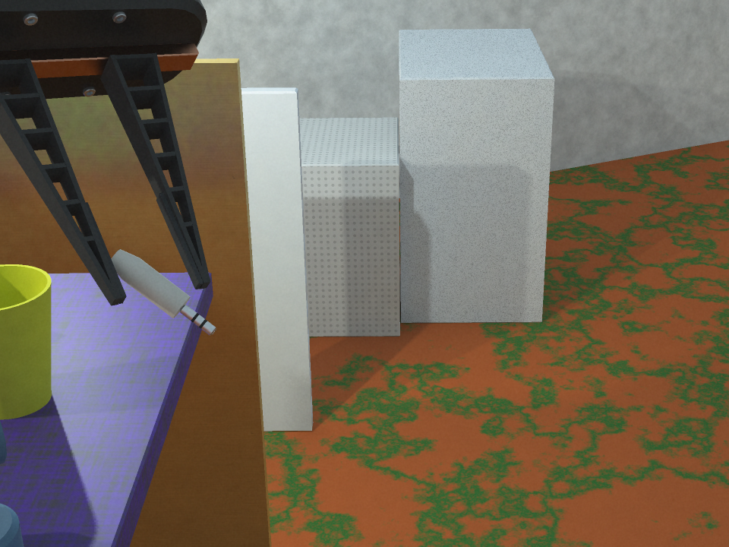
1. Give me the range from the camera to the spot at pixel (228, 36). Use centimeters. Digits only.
346.1
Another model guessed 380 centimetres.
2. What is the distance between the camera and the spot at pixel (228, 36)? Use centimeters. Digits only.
346.1
